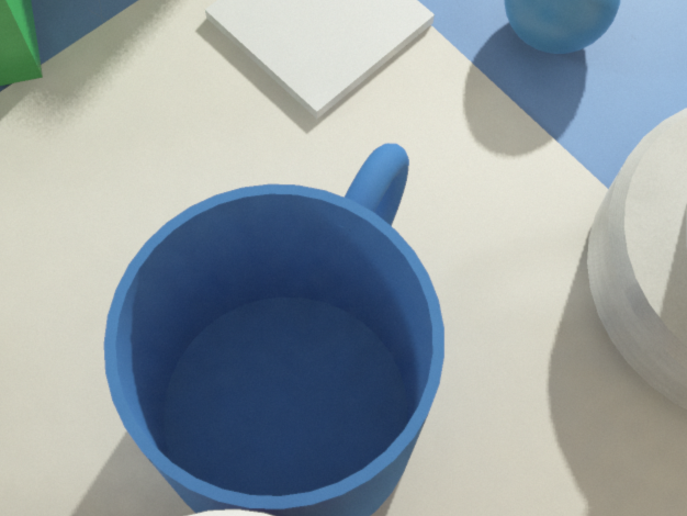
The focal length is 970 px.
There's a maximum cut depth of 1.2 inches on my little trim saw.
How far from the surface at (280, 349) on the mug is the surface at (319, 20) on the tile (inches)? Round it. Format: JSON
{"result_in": 5}

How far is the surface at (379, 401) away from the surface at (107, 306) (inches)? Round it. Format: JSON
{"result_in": 4}

